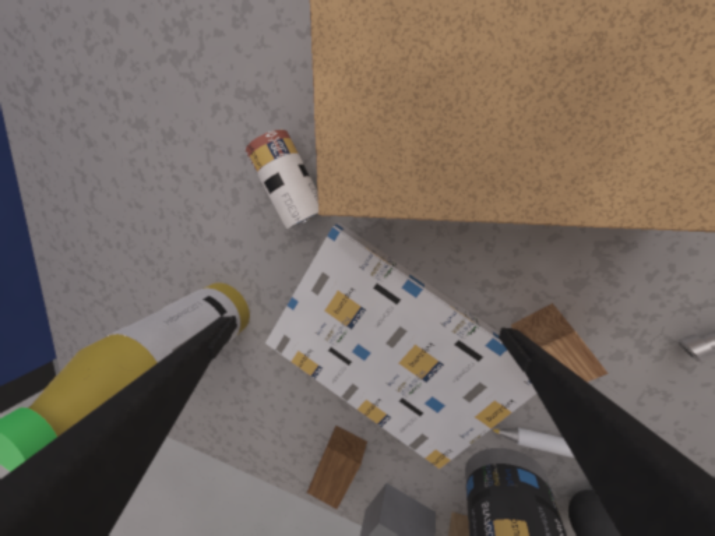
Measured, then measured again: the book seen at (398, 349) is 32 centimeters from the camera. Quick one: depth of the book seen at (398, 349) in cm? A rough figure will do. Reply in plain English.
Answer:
It's 32 centimeters.
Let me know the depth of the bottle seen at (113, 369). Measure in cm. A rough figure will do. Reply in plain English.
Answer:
Depth: 24 centimeters.
